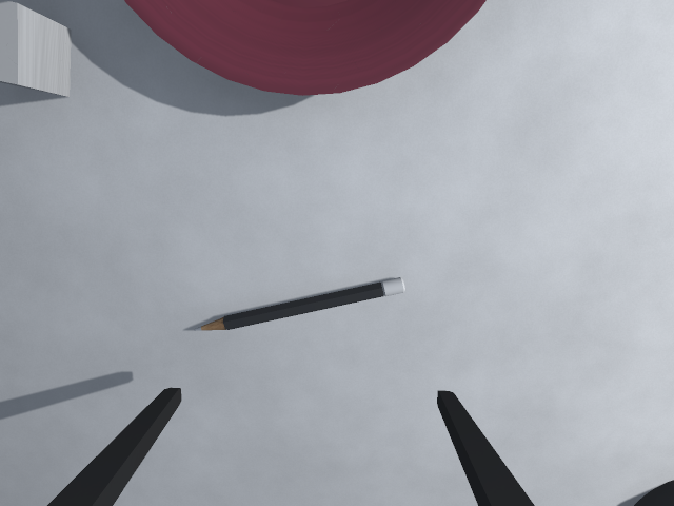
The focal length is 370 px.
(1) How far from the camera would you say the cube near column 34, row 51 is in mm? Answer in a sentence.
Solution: The z-distance from the camera to the cube near column 34, row 51 is 157 millimetres.
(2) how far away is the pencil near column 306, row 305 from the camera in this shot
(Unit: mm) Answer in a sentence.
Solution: Along the camera's viewing axis, the pencil near column 306, row 305 is 200 millimetres out.
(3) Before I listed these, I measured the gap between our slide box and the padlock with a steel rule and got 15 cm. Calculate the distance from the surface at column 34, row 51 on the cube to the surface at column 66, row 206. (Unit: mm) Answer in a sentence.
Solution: The distance from the surface at column 34, row 51 on the cube to the surface at column 66, row 206 is 73 millimetres.
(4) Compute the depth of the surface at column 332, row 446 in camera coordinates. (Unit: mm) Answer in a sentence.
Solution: The depth of the surface at column 332, row 446 is 231 millimetres.
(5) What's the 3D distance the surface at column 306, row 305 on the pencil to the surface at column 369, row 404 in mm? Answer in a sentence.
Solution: In the real scene, the surface at column 306, row 305 on the pencil and the surface at column 369, row 404 are separated by 77 millimetres, point to point.
